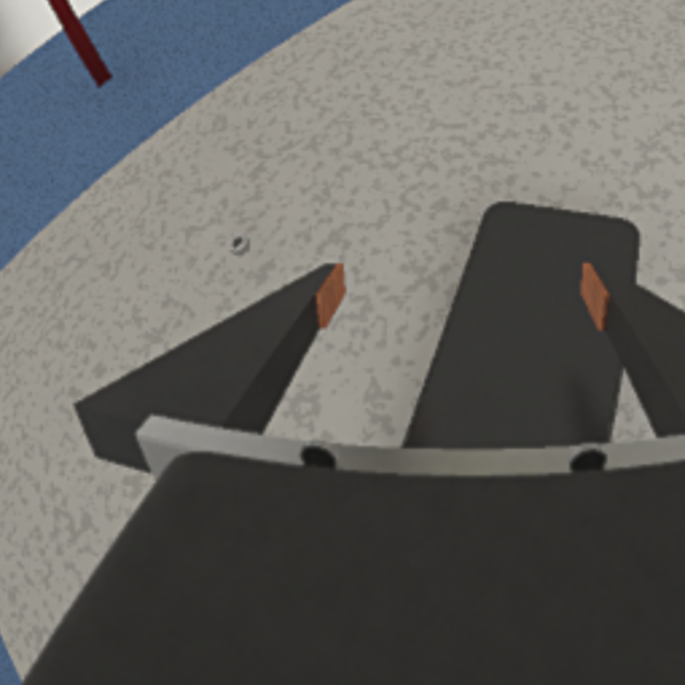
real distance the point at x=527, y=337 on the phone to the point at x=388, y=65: 20.8 centimeters.
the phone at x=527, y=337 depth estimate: 17.5 centimeters.
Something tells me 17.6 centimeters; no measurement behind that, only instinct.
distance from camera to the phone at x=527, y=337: 17.5 centimeters.
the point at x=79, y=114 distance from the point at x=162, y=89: 57.8 centimeters.
